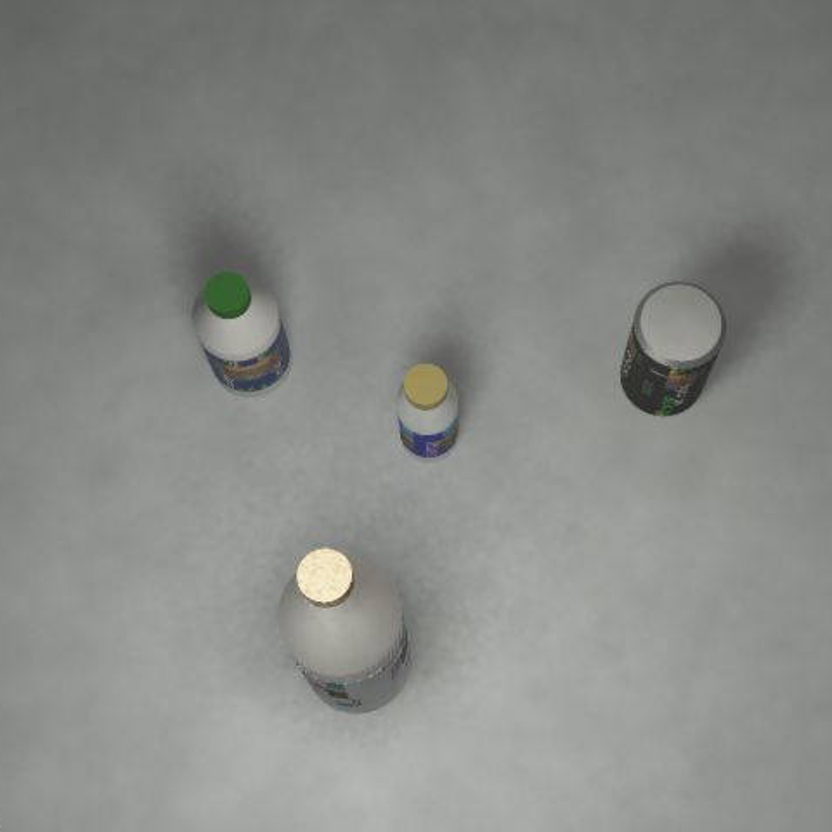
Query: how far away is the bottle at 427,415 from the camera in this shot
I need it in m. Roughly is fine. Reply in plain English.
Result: Its depth is about 1.15 meters.
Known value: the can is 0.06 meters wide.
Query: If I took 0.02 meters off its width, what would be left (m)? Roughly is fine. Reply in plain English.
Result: That would be 0.04 meters.
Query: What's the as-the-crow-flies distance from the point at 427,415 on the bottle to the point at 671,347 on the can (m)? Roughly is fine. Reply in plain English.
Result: Straight line: 0.17 meters.
